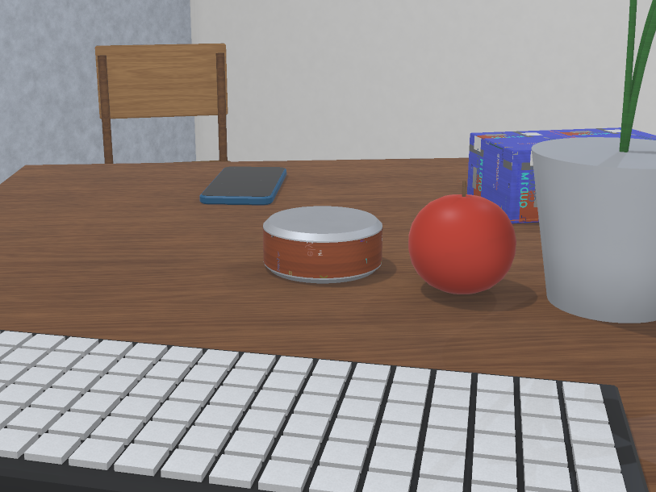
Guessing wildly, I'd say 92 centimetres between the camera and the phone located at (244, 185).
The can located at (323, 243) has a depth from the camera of 56 centimetres.
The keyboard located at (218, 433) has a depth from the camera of 34 centimetres.
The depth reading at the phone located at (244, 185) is 83 centimetres.
